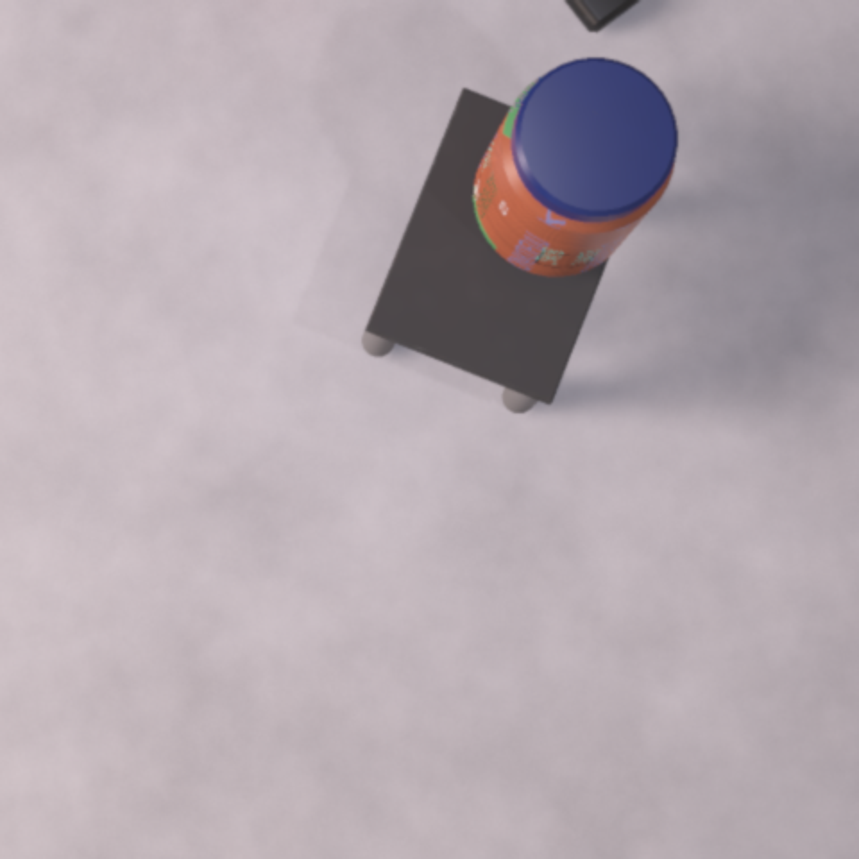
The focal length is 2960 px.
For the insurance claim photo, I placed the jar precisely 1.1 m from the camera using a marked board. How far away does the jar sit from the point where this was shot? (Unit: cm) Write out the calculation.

Distance ≈ 110.0 cm (given)
No estimate is needed, so the answer is 110.0 cm.
